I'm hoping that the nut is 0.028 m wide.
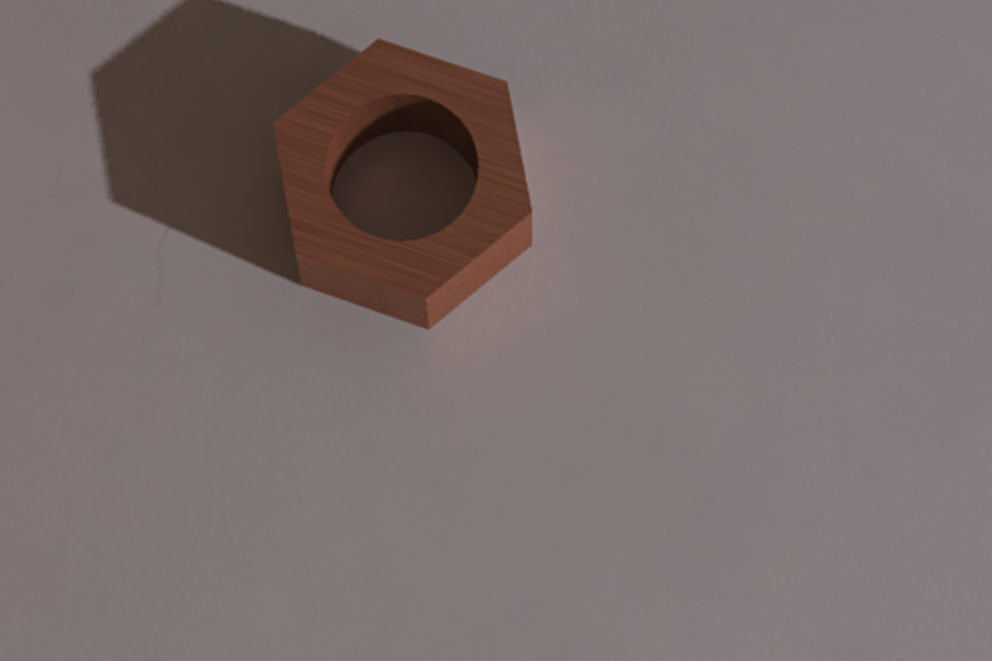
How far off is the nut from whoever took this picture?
Around 0.538 m.
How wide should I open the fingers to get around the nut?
I'd put it at 0.032 m.
